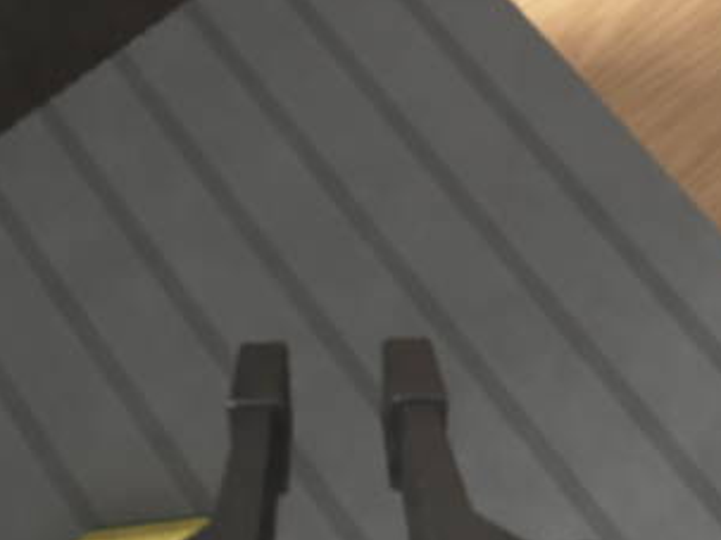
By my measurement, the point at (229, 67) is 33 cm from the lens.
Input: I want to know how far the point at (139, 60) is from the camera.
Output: 33 cm from the camera.
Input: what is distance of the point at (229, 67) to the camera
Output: That's 33 cm.
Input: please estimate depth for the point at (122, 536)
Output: The depth is 29 cm.
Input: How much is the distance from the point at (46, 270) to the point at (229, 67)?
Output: Straight line: 15 cm.
